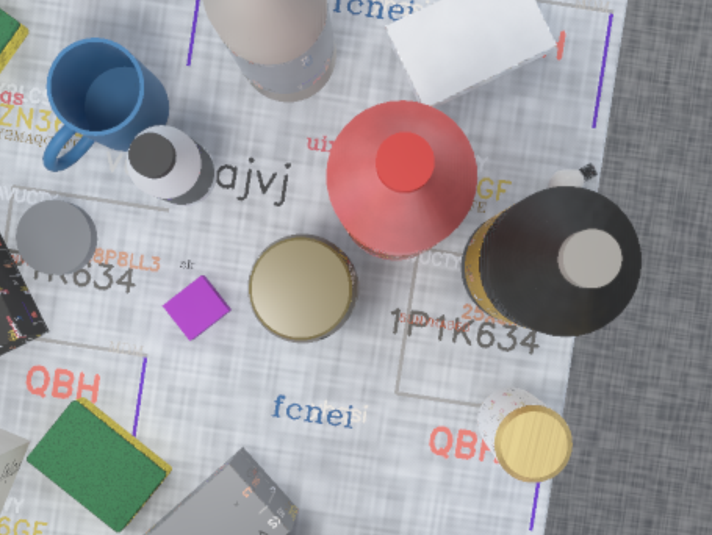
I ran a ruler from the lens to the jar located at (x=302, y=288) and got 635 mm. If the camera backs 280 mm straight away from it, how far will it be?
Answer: That would be 915 mm.
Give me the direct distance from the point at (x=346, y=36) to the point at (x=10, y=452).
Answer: It comes to 342 mm.
